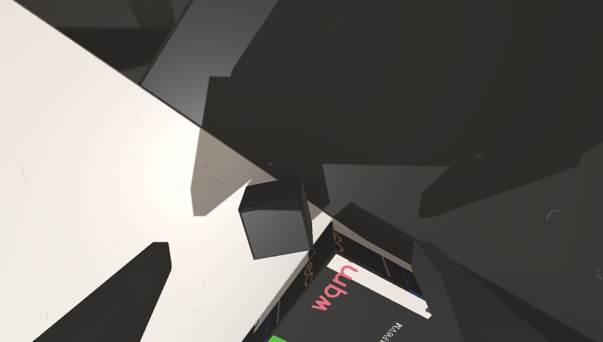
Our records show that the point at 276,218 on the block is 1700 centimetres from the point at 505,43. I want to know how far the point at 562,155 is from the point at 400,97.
7.8 centimetres
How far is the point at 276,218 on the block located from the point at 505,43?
It looks closer to 11.2 centimetres, so I'd double-check that 1700 centimetres.
